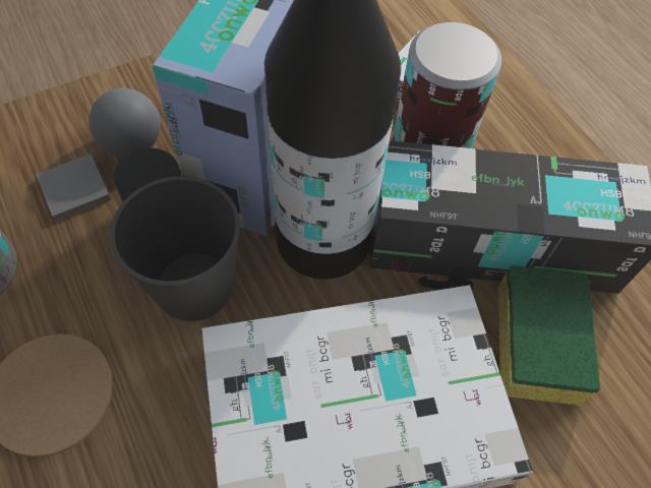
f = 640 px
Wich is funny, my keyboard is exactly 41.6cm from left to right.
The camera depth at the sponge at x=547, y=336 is 44.1cm.
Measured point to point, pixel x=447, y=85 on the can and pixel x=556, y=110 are 19.9cm apart.
